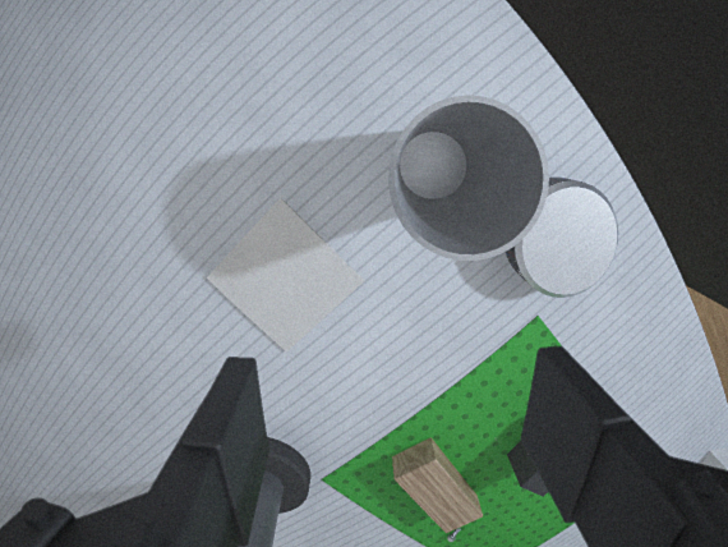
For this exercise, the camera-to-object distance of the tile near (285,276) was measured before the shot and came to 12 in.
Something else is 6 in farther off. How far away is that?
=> That comes to 18 in.
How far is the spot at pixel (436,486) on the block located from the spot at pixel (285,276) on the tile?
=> It comes to 8.6 in.
